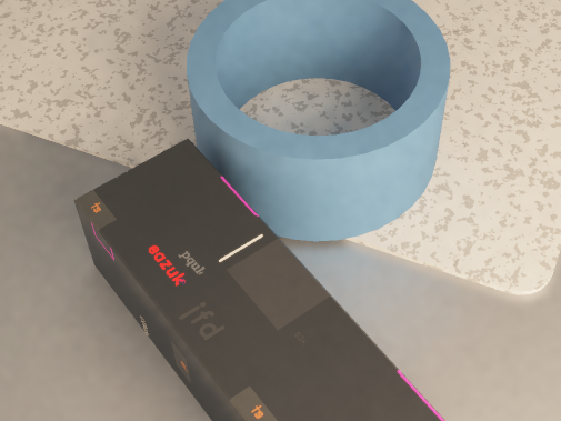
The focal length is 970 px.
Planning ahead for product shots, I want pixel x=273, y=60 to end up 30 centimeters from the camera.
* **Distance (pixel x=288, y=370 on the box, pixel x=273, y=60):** 16 centimeters
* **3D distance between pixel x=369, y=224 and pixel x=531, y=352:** 7.5 centimeters
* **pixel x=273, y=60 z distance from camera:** 40.7 centimeters
